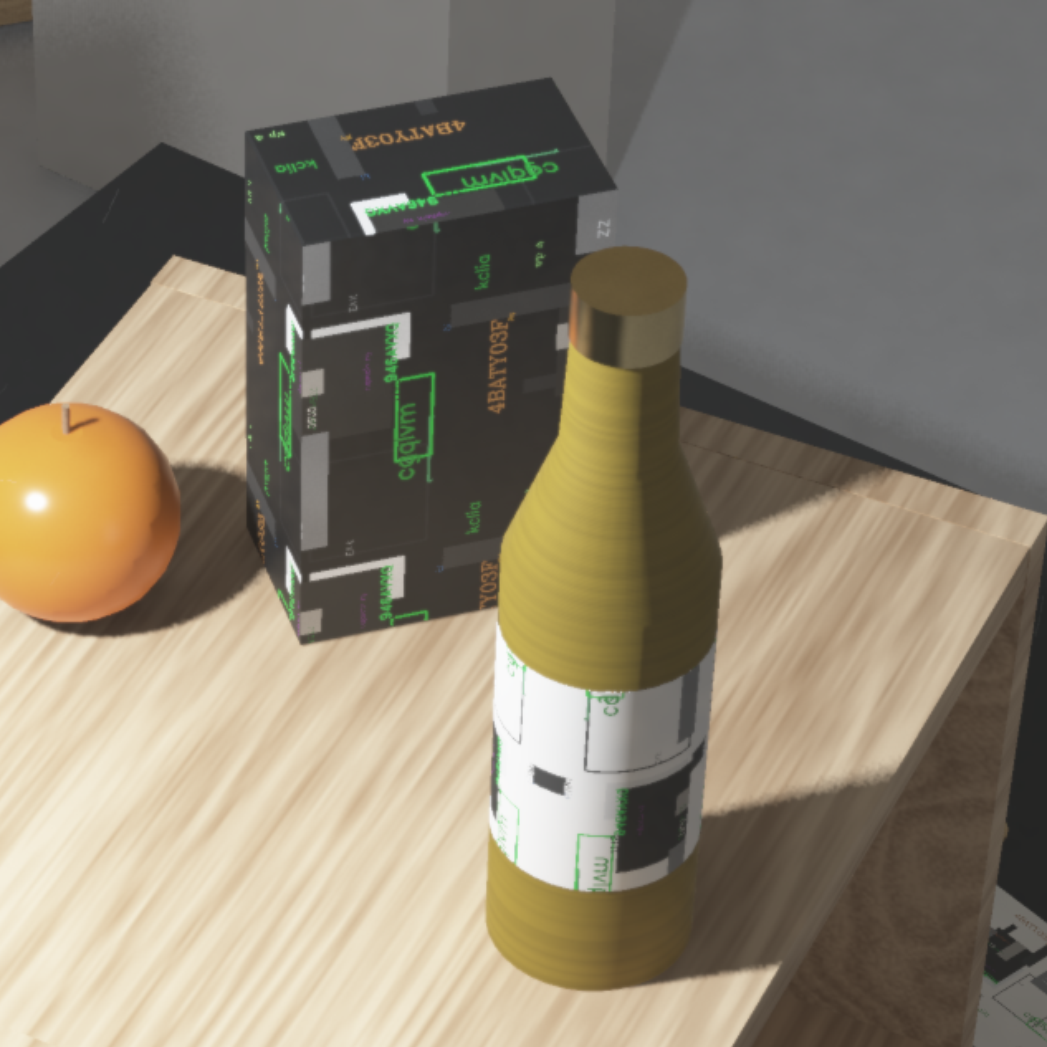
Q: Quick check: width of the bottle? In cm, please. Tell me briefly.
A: The bottle: about 6 cm.
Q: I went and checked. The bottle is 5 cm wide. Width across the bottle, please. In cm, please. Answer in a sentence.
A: It's 5 cm.
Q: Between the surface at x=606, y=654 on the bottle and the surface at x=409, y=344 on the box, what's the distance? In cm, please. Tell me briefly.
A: 14 cm
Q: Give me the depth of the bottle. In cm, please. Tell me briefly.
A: 107 cm from the camera.
